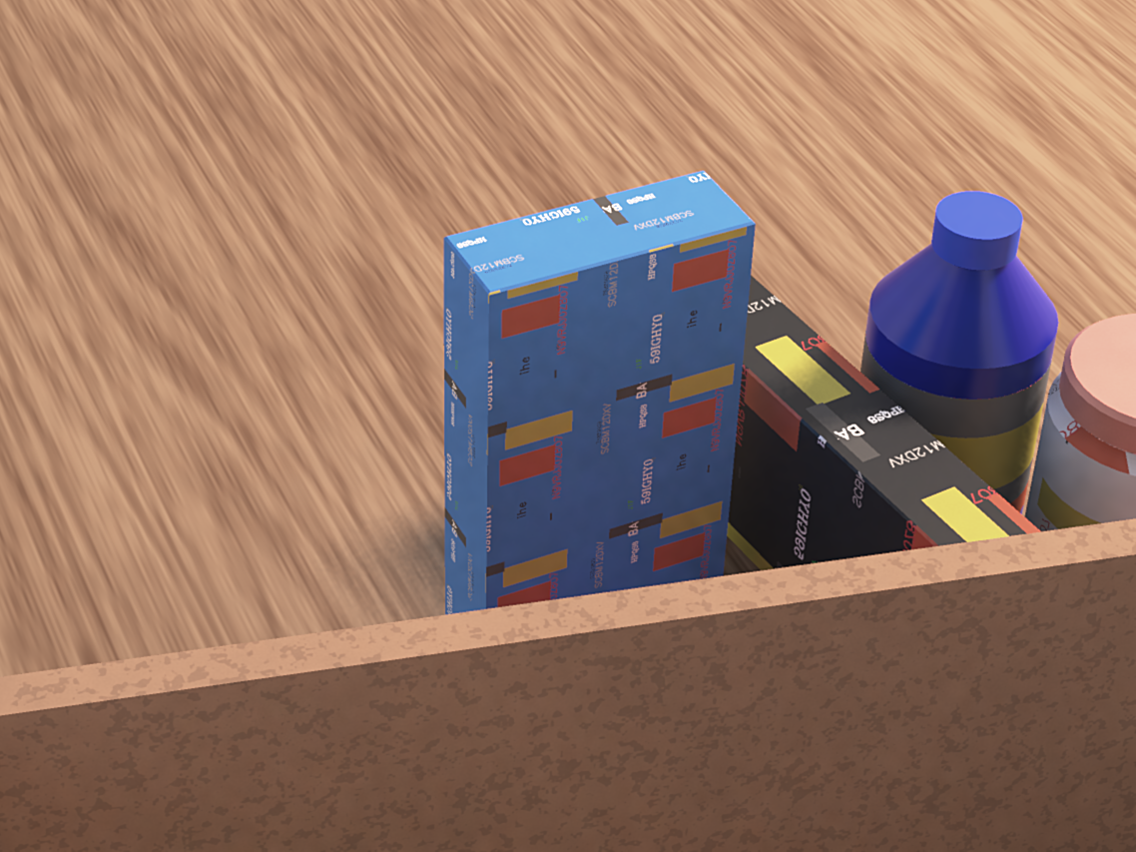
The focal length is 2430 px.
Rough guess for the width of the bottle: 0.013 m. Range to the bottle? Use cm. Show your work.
Real span ≈ 6.5 cm
Edges: (867, 326), (1050, 362)
Apparent span = √((1050 − 867)² + (362 − 326)²) = 187 px
Depth = focal length × real span / apparent span = 2430 × 6.5 / 187 = 84.5 cm
